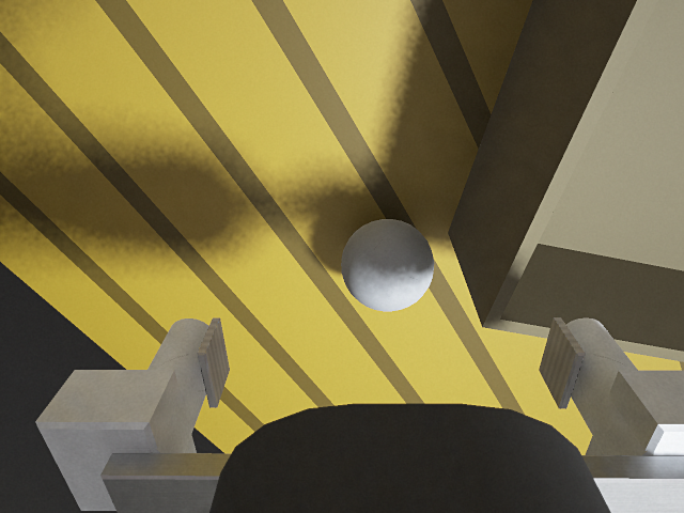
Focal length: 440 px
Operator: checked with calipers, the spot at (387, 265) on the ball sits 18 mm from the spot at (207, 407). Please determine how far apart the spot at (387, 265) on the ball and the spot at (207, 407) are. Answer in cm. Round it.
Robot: That 18 mm doesn't fit this picture. I'd estimate 18 cm.
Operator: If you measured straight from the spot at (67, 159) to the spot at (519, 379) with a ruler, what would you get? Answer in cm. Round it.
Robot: Roughly 27 cm.
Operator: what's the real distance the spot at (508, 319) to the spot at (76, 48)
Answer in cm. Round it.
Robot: The distance is about 20 cm.
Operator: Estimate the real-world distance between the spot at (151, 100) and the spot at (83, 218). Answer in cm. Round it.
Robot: 7 cm
